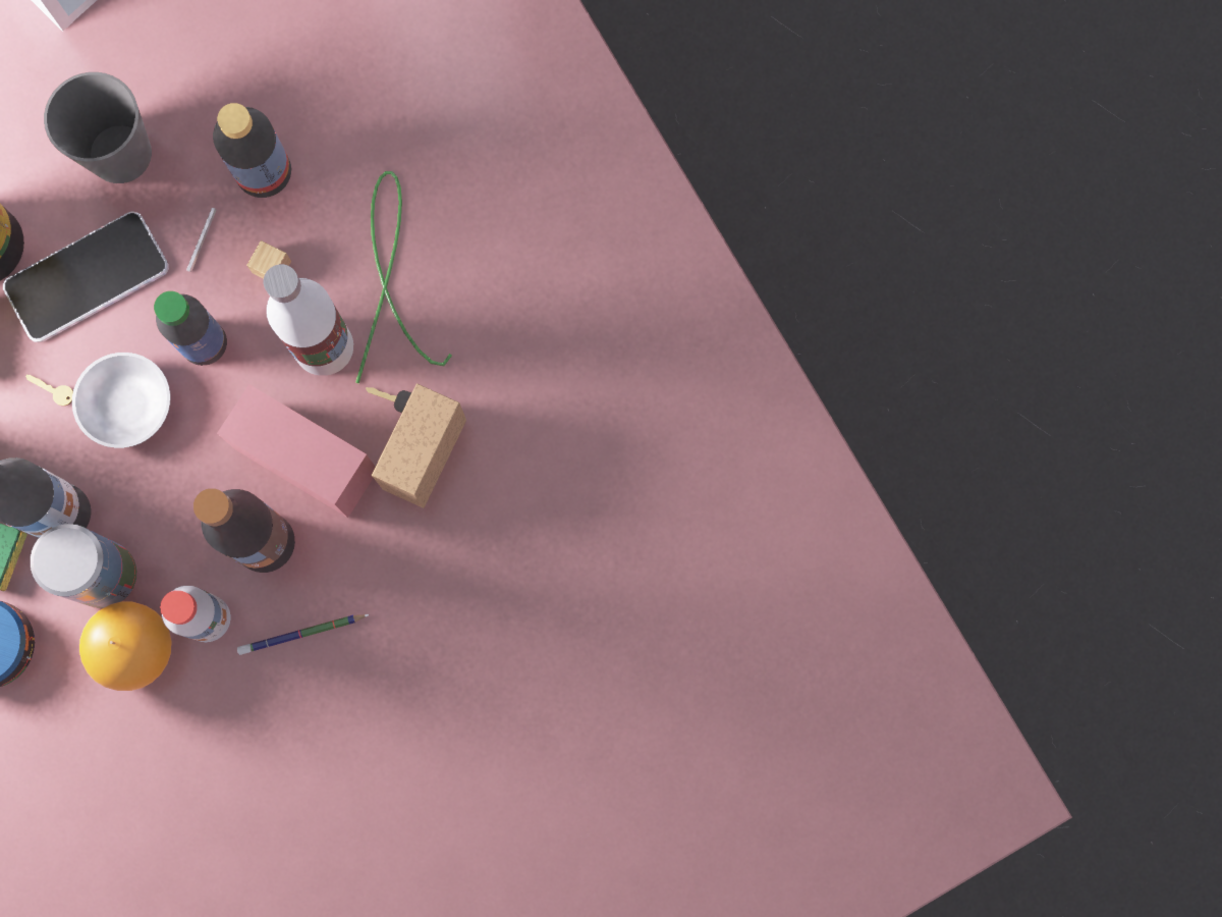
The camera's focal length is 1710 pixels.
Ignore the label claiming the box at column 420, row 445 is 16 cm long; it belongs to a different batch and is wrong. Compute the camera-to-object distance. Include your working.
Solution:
True size ≈ 10.4 cm
Edge pixels: (396, 494), (444, 395)
Size in pixels = √((444 - 396)² + (494 - 395)²) = 110 px
Depth = focal length · true size / size in pixels = 1710 · 10.4 / 110 = 161.7 cm
